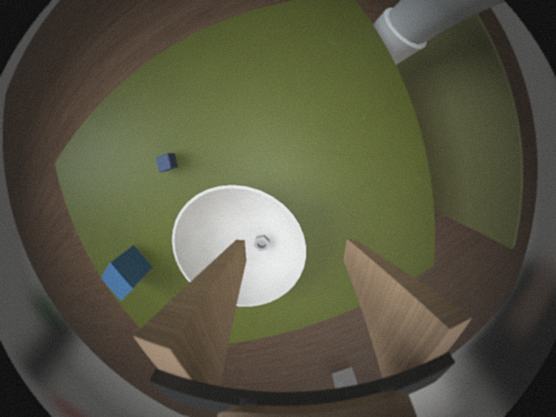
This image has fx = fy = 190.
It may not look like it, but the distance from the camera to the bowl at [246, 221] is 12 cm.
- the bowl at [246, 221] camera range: 12 cm
